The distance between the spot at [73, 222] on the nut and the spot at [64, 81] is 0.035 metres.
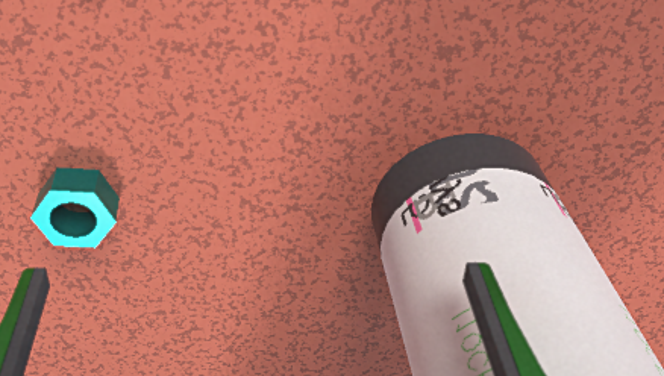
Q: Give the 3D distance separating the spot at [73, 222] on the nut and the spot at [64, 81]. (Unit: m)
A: 0.035
